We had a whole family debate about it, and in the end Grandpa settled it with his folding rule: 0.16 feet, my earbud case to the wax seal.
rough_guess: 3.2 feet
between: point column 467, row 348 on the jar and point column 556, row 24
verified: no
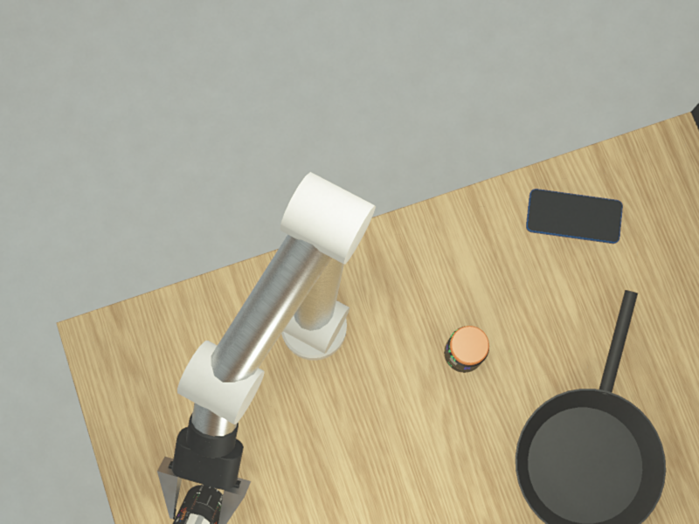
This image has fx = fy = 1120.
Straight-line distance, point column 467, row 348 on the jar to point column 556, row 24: 4.5 feet.
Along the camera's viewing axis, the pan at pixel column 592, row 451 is 6 feet out.
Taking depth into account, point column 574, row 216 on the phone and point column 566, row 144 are 3 feet apart.
